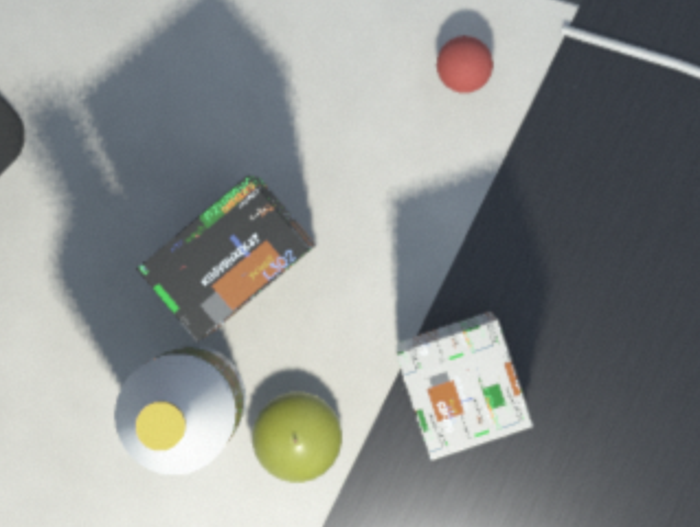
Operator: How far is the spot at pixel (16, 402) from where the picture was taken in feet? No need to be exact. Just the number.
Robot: 8
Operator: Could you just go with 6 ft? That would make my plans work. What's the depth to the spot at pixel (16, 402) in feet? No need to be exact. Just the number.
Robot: 8
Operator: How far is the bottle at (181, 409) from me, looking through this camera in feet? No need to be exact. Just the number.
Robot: 7
